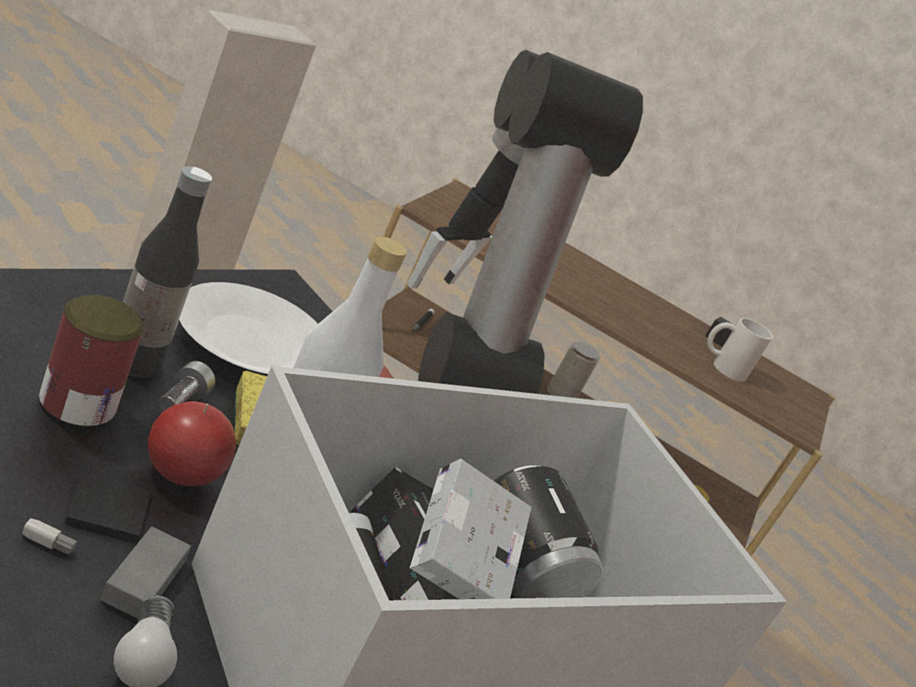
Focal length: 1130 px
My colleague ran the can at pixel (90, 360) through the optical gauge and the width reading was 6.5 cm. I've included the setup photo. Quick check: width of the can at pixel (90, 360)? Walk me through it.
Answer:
Actual size: about 6.5 cm (as stated)
Answer: 6.5 cm
